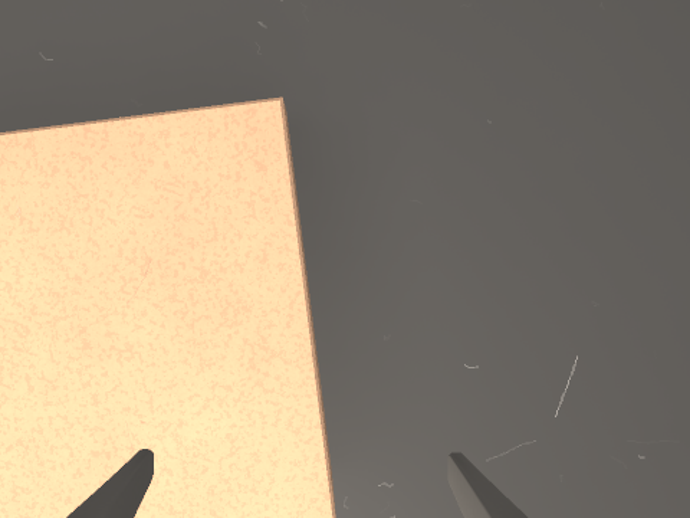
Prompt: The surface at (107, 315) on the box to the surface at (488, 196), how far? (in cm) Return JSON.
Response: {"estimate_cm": 12}

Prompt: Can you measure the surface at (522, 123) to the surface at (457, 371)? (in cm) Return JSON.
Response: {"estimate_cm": 8}

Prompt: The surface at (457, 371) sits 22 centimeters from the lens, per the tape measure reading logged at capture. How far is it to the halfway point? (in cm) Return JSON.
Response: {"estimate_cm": 11}

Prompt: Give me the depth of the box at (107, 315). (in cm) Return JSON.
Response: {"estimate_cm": 17}

